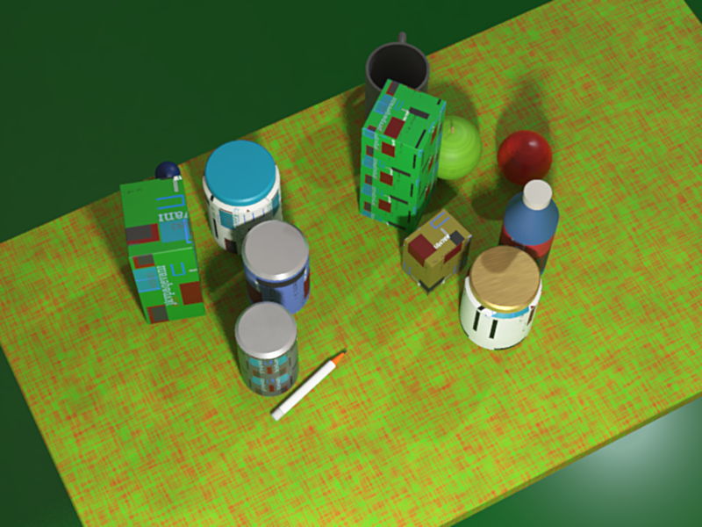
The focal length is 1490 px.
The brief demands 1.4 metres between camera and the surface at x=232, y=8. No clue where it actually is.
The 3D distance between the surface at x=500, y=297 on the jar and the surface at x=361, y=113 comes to 0.35 metres.
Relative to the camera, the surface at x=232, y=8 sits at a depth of 3.03 metres.
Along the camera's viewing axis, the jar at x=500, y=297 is 1.61 metres out.
